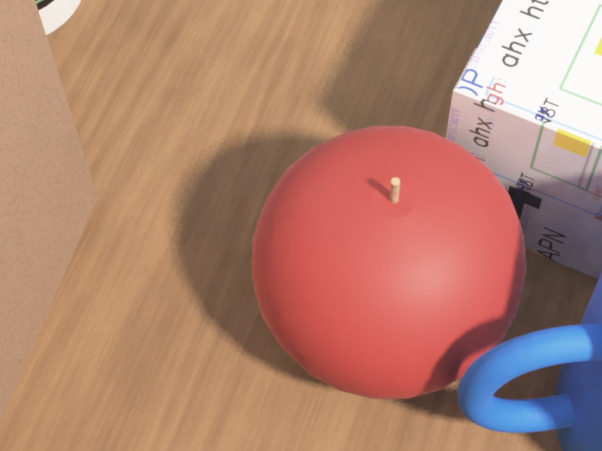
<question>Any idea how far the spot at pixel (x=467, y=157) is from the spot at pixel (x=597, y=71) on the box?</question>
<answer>1.9 inches.</answer>
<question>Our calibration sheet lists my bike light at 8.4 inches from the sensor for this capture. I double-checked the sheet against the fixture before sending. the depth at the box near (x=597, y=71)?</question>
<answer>15 inches.</answer>
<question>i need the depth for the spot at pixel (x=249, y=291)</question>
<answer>17.1 inches.</answer>
